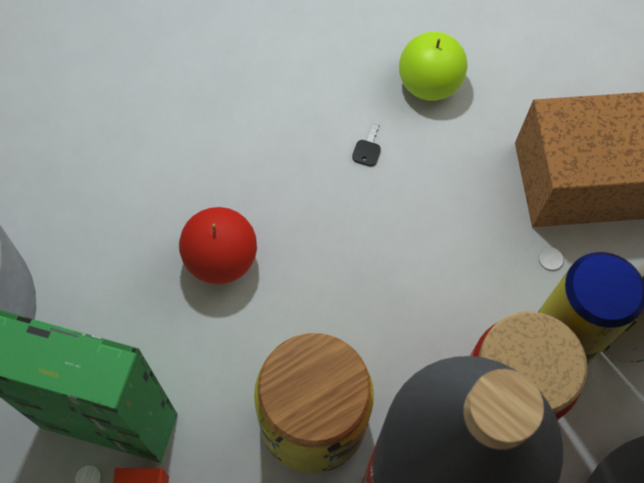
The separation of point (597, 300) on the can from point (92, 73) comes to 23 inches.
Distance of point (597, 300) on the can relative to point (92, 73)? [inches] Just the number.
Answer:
23
